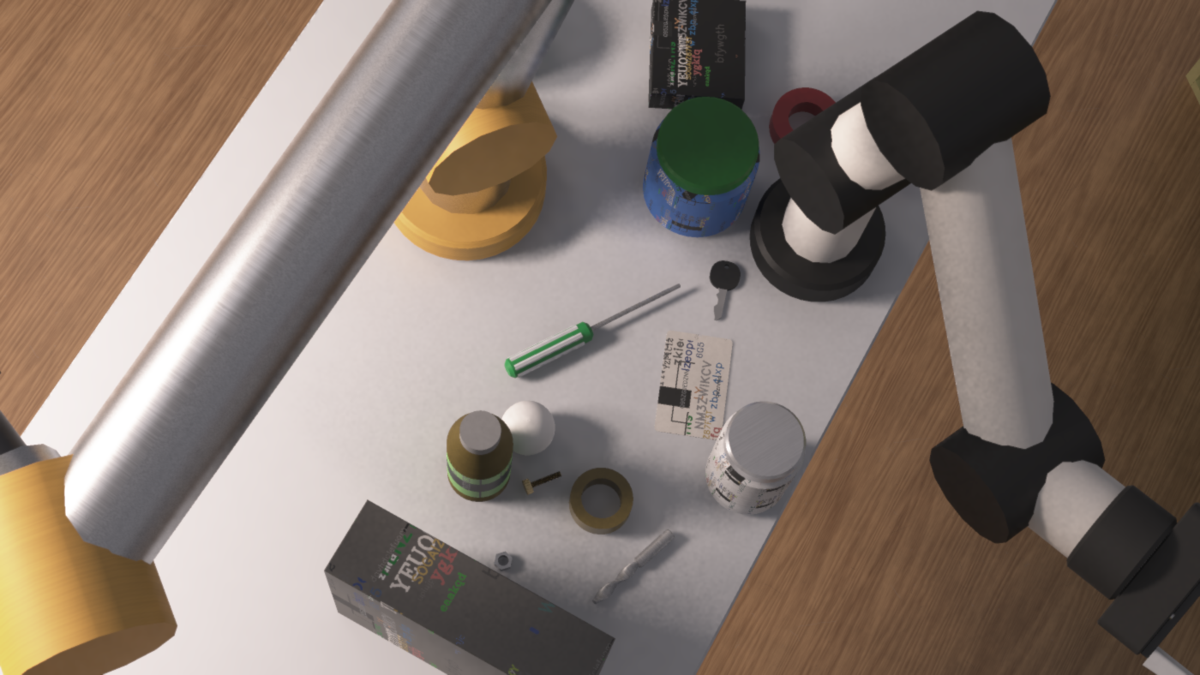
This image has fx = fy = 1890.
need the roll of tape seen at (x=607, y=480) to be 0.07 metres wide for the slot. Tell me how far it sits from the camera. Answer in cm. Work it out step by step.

Physical size: about 4.9 cm
Edges: (569, 501), (633, 501)
Apparent size = 633 - 569 = 64 px
Distance = focal length * physical size / apparent size = 1890 * 4.9 / 64 = 144.7 cm
